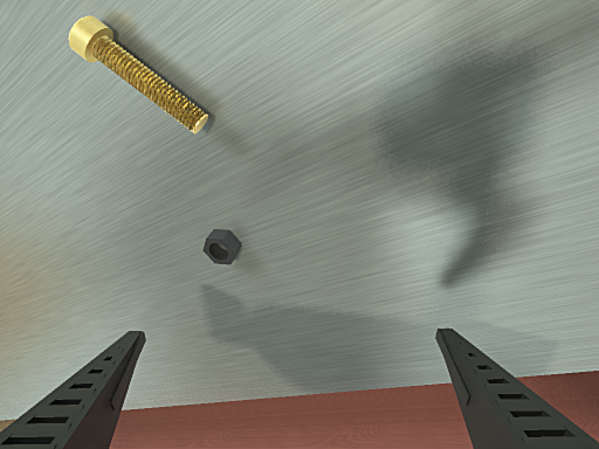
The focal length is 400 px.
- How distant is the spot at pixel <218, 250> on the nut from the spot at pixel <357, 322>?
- 6.6 cm or so.
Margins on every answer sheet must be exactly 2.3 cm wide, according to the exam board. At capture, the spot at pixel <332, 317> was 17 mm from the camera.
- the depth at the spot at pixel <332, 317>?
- That 17 mm doesn't fit this picture. I'd estimate 17.1 cm.
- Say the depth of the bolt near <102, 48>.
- That's 12.3 cm.
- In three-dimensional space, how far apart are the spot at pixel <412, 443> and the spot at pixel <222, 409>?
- My estimate is 40.6 cm.
